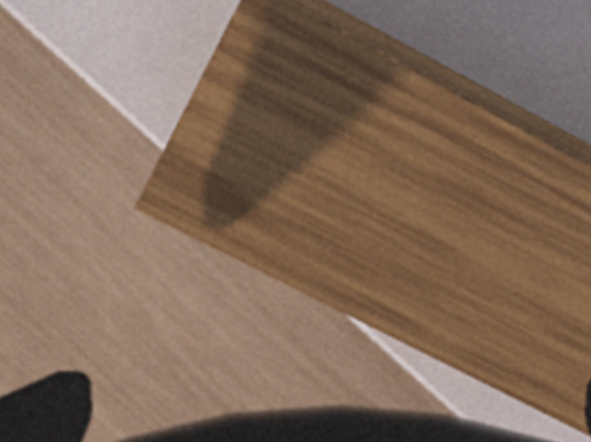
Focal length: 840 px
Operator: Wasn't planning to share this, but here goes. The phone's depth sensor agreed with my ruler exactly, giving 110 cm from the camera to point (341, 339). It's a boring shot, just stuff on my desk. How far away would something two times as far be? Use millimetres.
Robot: 2200 mm
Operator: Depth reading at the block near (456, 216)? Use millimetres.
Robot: 132 mm
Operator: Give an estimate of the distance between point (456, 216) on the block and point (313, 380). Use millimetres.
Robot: 1009 mm
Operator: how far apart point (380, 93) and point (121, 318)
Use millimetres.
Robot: 1017 mm
